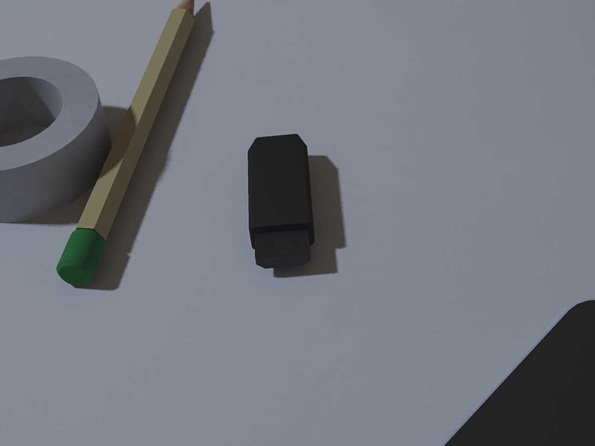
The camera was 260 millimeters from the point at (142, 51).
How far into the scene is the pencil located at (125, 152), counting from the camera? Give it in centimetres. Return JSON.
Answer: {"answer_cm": 22.3}
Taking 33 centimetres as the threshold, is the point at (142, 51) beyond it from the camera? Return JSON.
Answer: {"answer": false}
